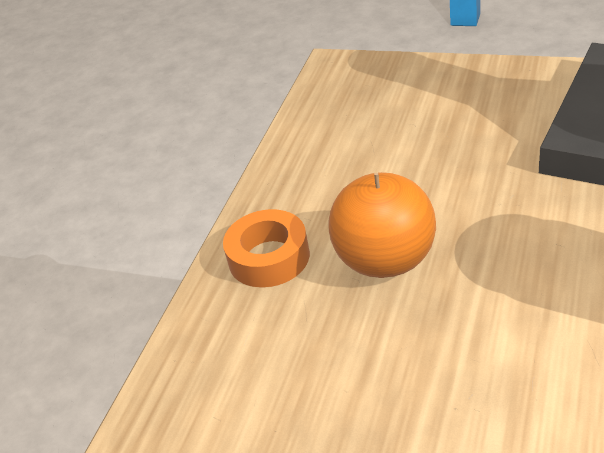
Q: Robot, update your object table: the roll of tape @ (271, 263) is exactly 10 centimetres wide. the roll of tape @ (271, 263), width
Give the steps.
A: Real size ~ 10.0 cm (as stated)
So the width is 10.0 cm.
